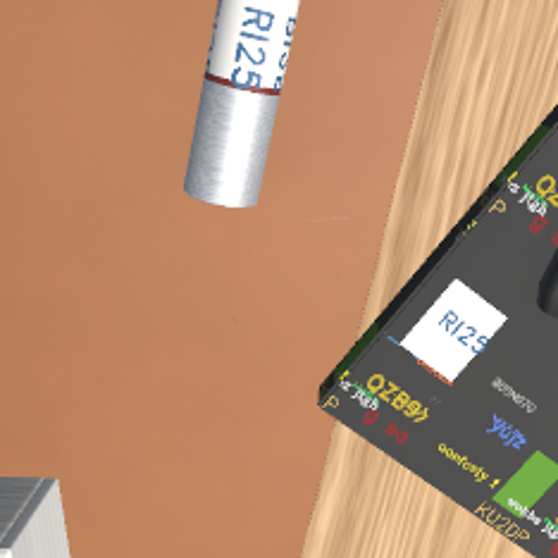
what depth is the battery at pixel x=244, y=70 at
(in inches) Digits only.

8

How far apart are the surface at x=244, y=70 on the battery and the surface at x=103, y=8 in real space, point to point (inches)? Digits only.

1.9

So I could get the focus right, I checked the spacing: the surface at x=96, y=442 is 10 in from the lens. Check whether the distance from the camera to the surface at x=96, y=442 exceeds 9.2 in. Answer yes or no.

Yes

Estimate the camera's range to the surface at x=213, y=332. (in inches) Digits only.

9.4

